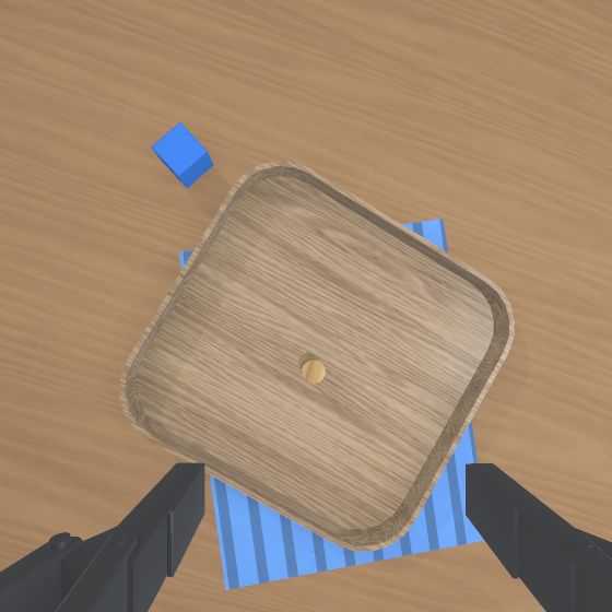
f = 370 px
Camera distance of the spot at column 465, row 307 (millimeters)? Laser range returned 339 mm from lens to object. 339 mm
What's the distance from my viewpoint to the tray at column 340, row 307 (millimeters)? About 331 mm
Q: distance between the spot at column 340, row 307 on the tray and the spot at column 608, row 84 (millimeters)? About 339 mm
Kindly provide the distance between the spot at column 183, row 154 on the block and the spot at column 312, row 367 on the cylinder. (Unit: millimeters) About 198 mm
